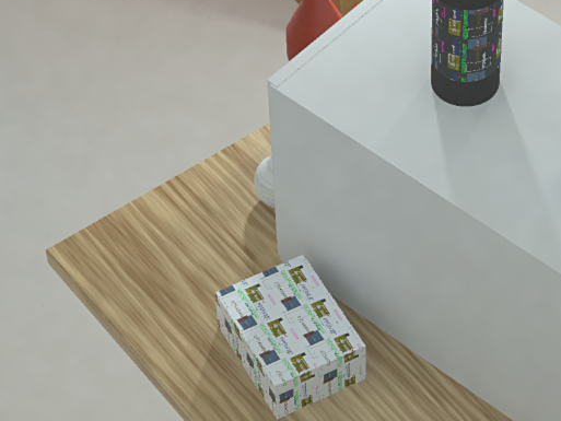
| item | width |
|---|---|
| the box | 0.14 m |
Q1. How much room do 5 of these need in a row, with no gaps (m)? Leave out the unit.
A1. 0.7

